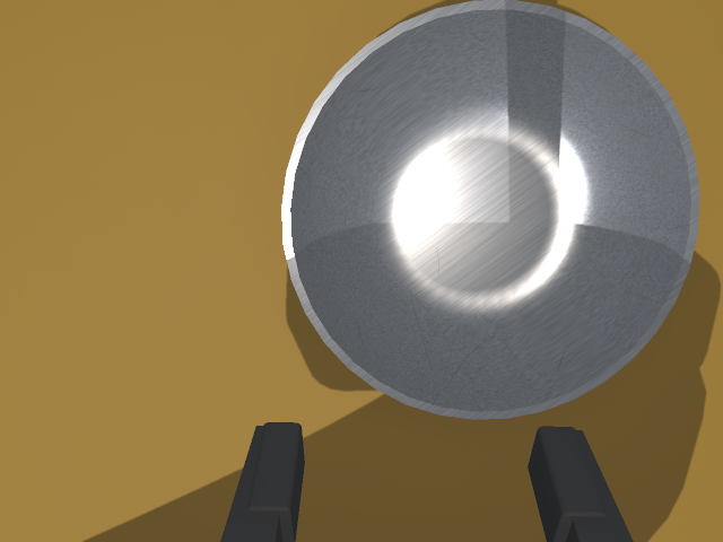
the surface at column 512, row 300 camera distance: 23.1 cm
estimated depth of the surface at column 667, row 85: 22.3 cm
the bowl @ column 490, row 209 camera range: 22.5 cm
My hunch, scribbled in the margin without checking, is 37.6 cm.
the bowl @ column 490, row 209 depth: 22.5 cm
